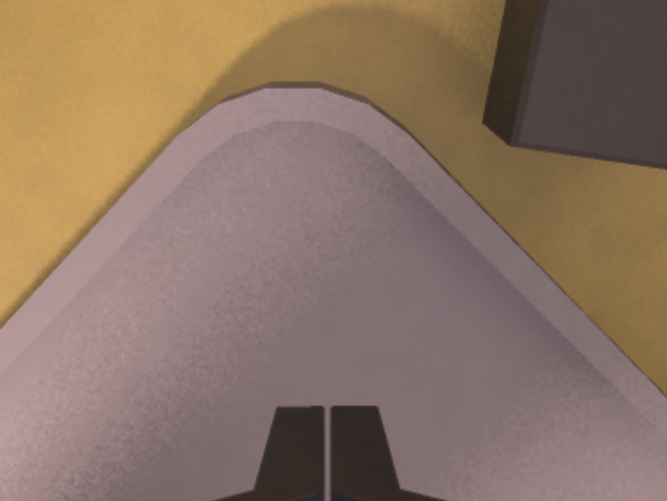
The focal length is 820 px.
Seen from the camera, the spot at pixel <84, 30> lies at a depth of 18 cm.
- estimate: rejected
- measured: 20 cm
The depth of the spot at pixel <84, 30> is 20 cm.
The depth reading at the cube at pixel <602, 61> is 16.6 cm.
